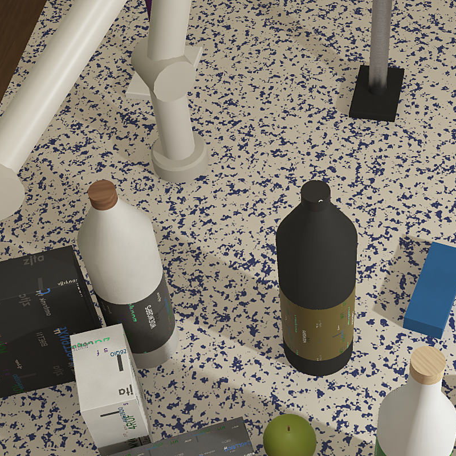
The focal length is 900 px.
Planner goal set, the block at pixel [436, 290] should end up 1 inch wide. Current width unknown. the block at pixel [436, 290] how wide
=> 1.9 inches or so.
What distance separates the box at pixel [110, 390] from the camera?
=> Roughly 39.2 inches from the viewpoint.
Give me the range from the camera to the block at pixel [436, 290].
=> Maybe 45.6 inches.
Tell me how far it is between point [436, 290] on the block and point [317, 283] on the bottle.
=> About 10.3 inches.
